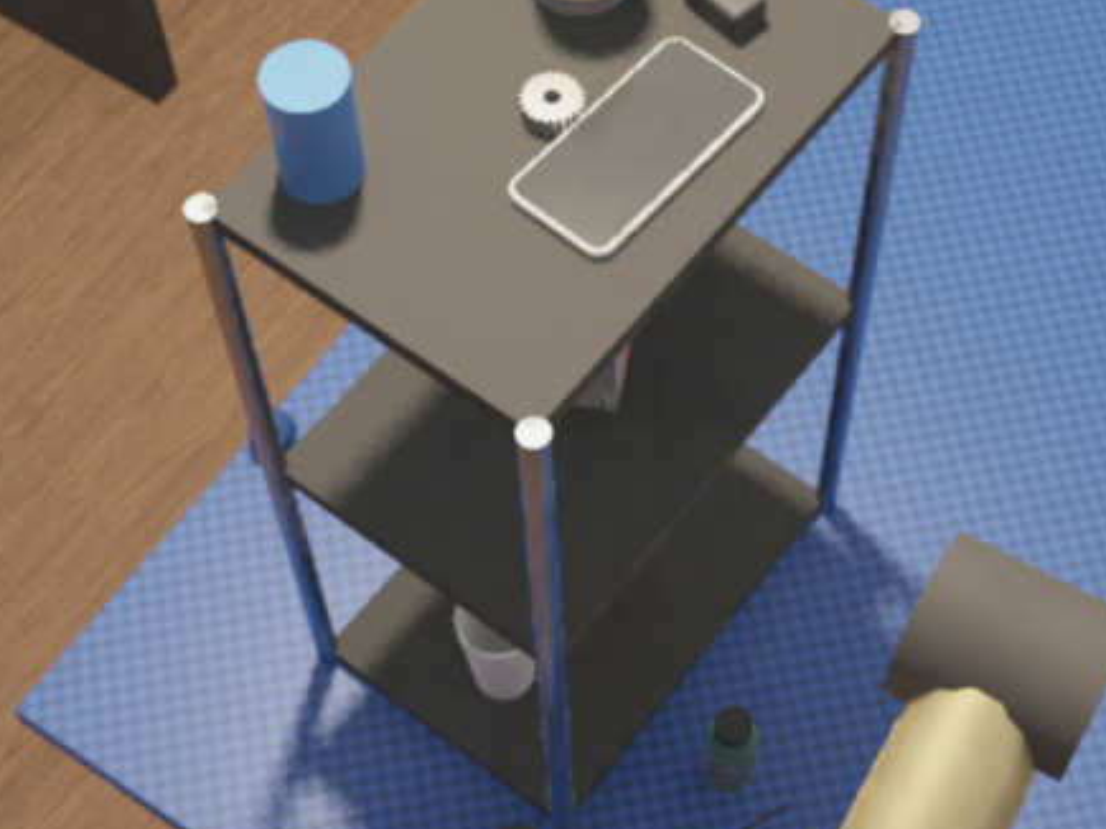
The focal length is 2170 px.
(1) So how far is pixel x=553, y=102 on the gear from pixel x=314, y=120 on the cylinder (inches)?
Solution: 6.5 inches
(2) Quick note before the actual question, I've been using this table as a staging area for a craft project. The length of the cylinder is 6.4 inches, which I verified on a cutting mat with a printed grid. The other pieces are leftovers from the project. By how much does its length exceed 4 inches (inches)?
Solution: 2.4 inches
